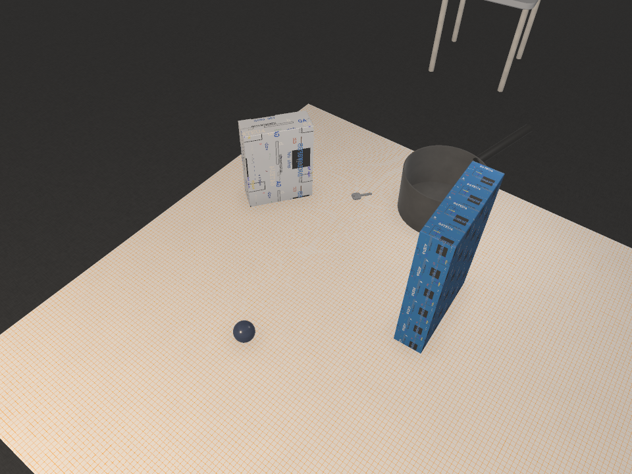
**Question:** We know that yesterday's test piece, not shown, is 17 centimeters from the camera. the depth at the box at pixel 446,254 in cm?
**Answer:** 82.6

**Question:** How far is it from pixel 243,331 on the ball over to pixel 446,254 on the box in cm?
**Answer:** 41.4

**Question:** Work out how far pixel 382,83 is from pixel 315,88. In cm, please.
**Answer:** 35.9

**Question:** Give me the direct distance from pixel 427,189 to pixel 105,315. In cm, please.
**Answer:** 79.8

